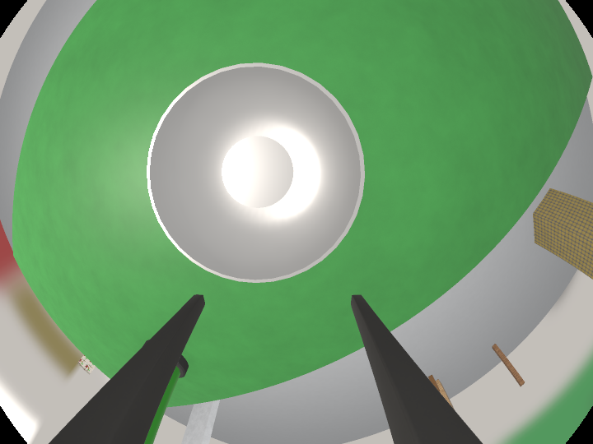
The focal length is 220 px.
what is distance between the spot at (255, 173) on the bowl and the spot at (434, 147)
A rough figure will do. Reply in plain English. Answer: About 7 in apart.
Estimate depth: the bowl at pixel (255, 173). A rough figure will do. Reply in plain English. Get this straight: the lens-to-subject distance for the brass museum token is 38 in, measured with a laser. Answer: Close to 7 in.
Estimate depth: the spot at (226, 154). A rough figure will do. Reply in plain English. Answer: Depth: 7 in.
